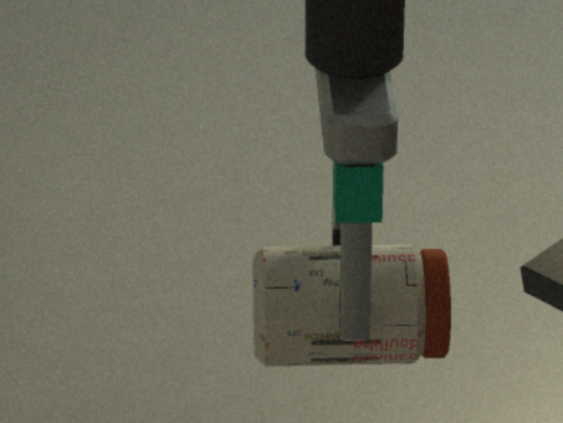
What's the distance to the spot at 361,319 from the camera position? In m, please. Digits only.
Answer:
1.27
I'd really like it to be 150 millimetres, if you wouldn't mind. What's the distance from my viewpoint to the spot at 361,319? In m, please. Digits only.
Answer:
1.27
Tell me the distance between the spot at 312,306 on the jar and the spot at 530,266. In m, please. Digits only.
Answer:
0.6
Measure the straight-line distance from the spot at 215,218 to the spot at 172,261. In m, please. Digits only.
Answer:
0.11
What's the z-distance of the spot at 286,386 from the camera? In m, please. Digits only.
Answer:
2.96
